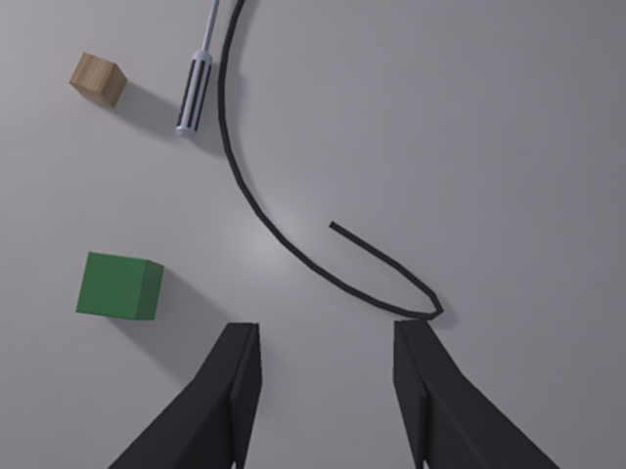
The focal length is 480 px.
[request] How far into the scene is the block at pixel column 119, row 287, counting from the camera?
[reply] 30.6 cm.
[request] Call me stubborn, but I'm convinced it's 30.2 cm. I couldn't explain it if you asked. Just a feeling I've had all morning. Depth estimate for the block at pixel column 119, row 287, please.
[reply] 30.6 cm.
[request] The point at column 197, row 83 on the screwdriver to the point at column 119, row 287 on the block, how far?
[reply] 16 cm.
